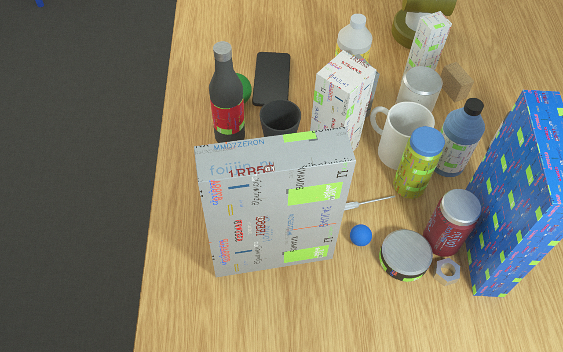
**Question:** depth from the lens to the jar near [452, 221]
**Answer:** That's 851 mm.

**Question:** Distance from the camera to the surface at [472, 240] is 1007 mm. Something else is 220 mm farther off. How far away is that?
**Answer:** That comes to 1227 mm.

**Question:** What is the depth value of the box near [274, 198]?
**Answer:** Depth: 799 mm.

